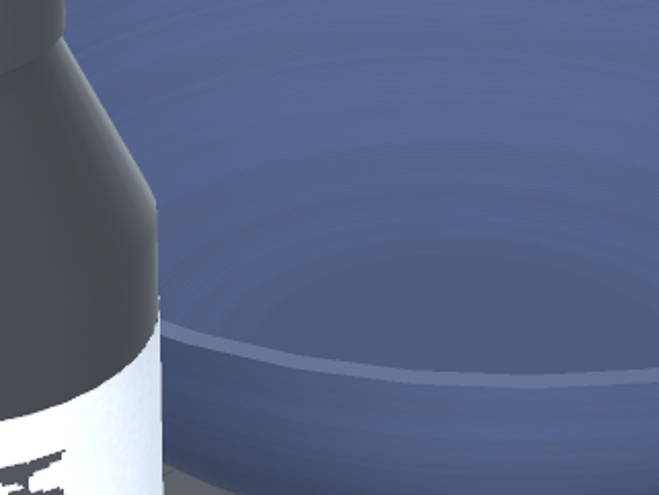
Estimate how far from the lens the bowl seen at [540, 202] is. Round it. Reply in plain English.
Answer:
Along the camera's viewing axis, the bowl seen at [540, 202] is 45 cm out.
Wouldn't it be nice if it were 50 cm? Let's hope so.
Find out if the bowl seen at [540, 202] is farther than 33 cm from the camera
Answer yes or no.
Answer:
yes
